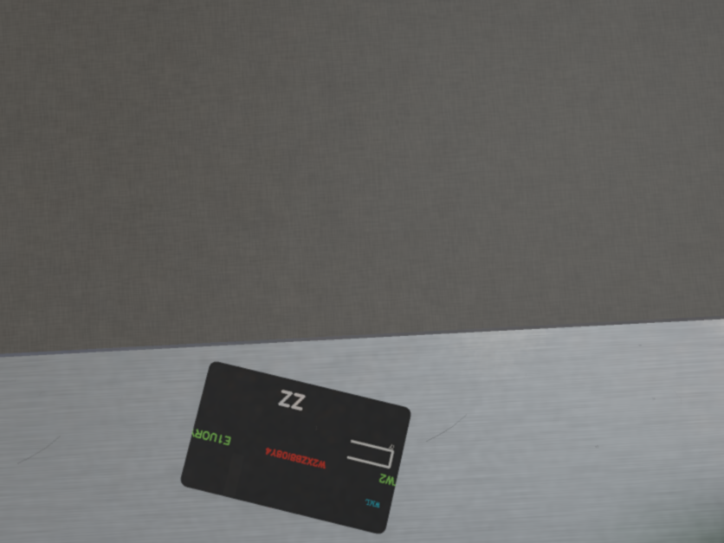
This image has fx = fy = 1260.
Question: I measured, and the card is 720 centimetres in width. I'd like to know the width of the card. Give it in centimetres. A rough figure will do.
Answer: 720 centimetres can't be right. It looks like about 5 centimetres.

